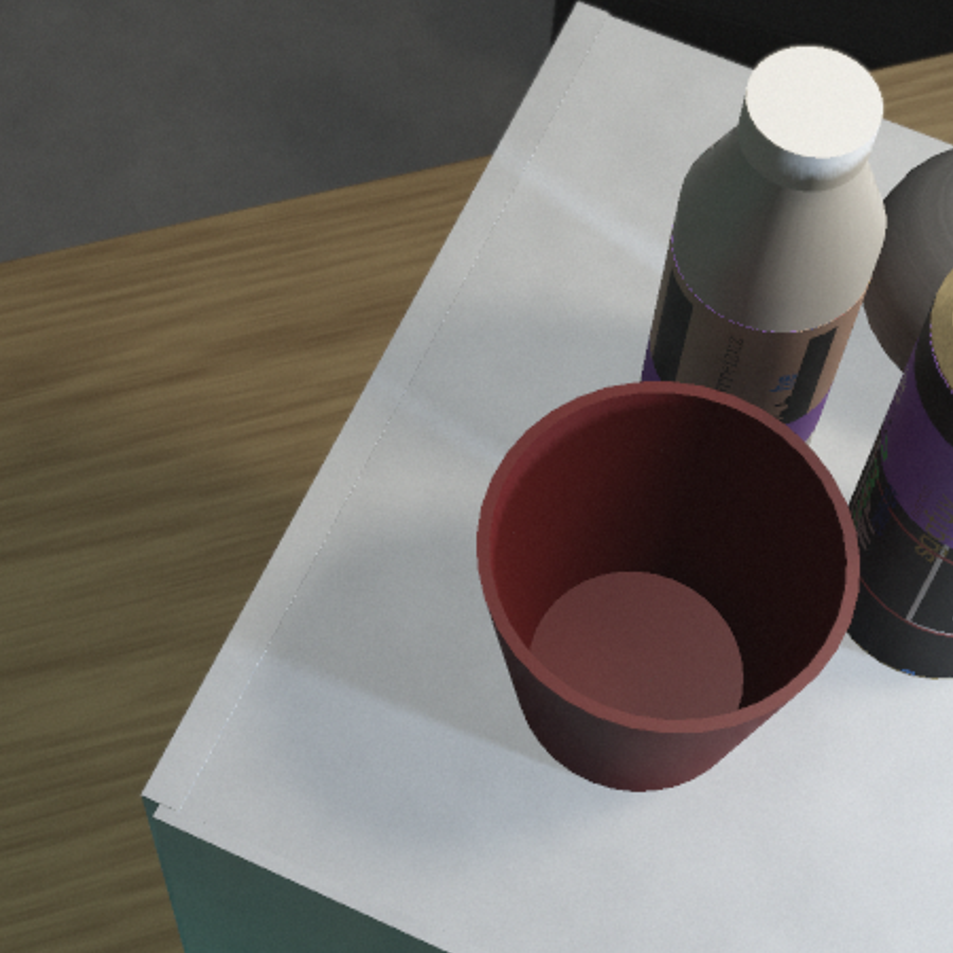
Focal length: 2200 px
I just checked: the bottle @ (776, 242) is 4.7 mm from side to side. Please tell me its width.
I think there's been a mix-up: it looks like 4.7 centimetres, not 4.7 mm.
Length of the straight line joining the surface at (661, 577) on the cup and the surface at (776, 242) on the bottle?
That's roughly 11.5 centimetres.
